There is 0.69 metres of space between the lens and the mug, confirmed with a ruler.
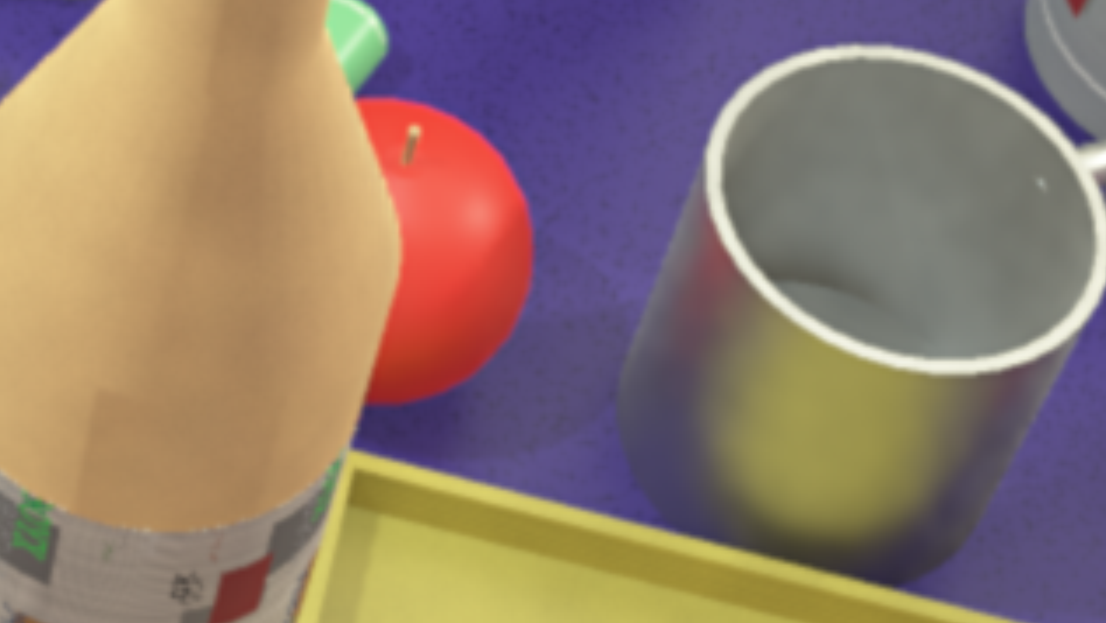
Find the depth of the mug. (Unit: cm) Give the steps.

Distance = 69.0 cm (from the question)
No estimate is needed, so the answer is 69.0 cm.
